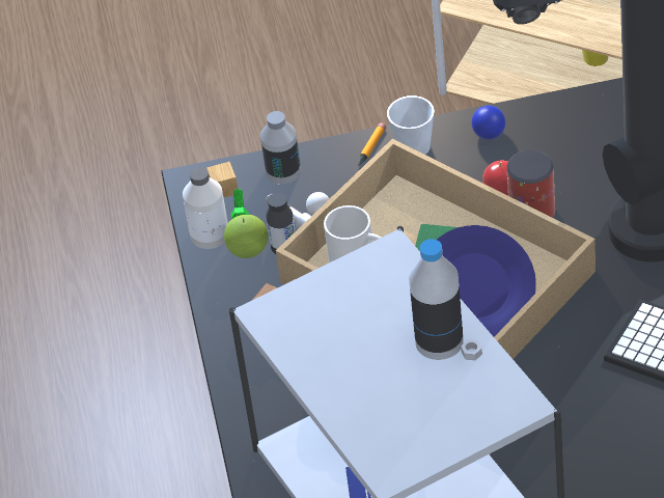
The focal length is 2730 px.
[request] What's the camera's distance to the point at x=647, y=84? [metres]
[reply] 4.06 m
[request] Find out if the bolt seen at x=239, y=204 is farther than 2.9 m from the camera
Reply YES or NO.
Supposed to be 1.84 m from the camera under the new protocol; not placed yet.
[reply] YES
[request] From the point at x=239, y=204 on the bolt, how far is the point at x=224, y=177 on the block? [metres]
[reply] 0.05 m
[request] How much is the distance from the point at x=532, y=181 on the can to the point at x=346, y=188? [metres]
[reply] 0.3 m
